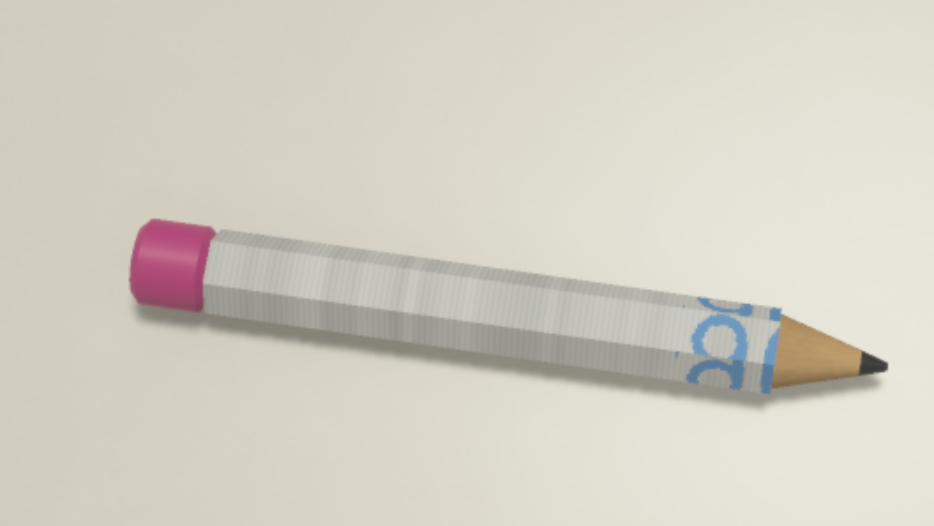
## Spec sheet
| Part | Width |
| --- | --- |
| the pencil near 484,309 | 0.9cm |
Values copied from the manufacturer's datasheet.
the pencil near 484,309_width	0.9cm.
